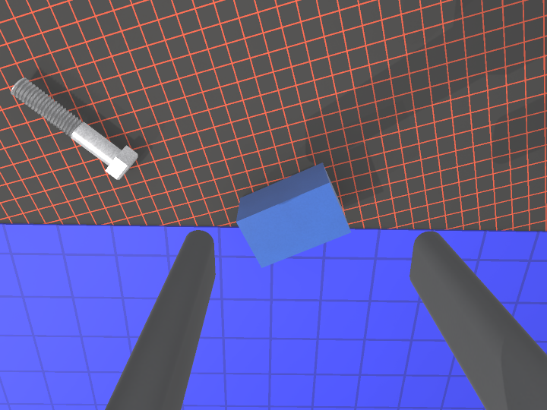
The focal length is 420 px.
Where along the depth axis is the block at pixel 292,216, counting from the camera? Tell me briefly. 193 millimetres, roughly.
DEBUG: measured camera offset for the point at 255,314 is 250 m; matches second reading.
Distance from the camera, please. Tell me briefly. About 250 millimetres, going by the photo. Is 250 m a typo?
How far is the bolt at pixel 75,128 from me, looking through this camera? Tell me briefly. Roughly 194 millimetres from the viewpoint.
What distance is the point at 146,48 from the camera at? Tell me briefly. Depth: 191 millimetres.
